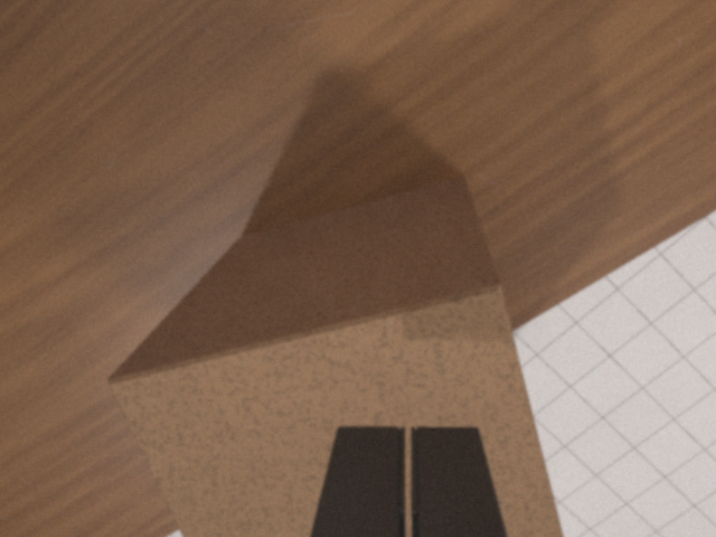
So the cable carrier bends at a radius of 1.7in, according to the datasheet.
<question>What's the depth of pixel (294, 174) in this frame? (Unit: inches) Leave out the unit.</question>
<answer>7.5</answer>
